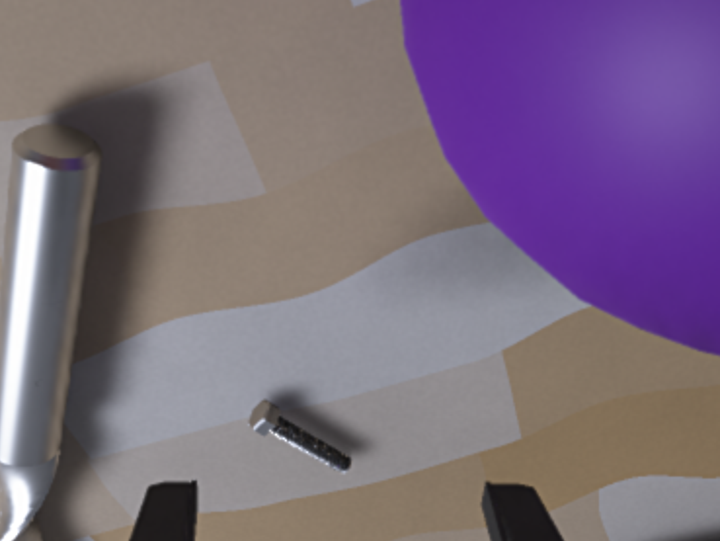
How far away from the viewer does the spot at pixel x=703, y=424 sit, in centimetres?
15.5 cm
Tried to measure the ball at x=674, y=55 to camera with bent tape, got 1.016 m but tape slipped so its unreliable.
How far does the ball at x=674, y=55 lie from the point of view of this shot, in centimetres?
5.4 cm
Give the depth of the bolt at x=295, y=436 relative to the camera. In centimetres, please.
14.3 cm
